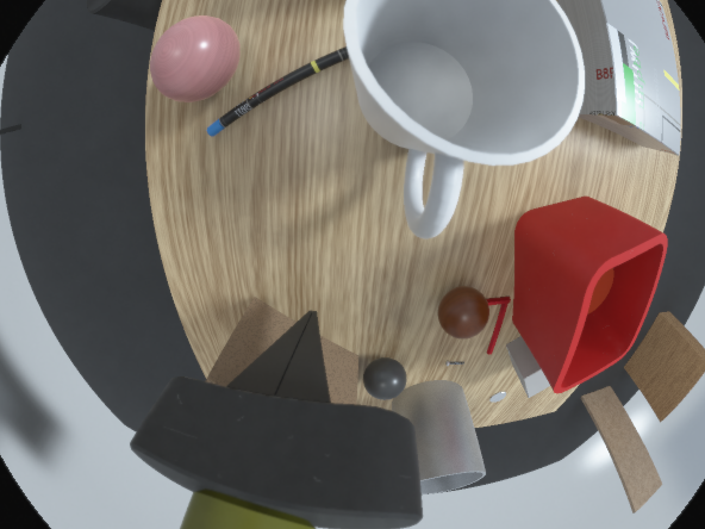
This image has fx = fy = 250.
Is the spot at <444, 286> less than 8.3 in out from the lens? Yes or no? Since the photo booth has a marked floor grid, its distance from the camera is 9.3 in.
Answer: no
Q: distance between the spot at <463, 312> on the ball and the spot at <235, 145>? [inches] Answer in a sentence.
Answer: It comes to 9.5 in.
